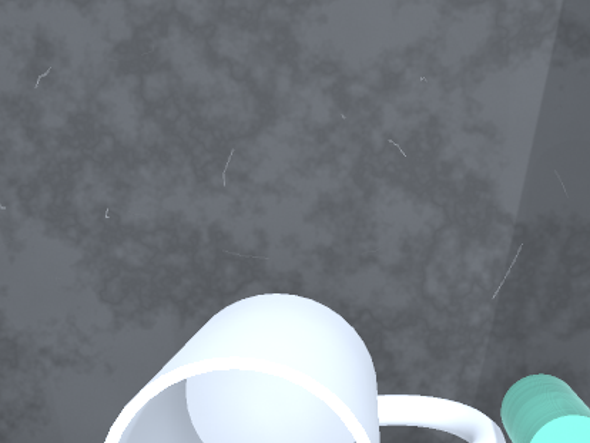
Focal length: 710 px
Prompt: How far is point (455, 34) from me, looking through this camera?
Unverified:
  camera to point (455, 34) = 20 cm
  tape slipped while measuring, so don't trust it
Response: roughly 23.6 cm

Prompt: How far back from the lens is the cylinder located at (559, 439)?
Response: roughly 20.3 cm

